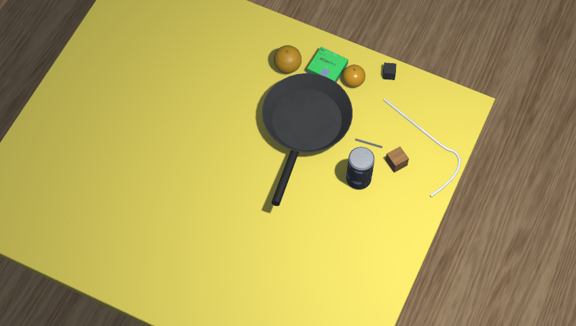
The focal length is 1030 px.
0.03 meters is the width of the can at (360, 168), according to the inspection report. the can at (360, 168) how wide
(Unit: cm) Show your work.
Real size = 3.0 cm (your figure)
So the width is 3.0 cm.
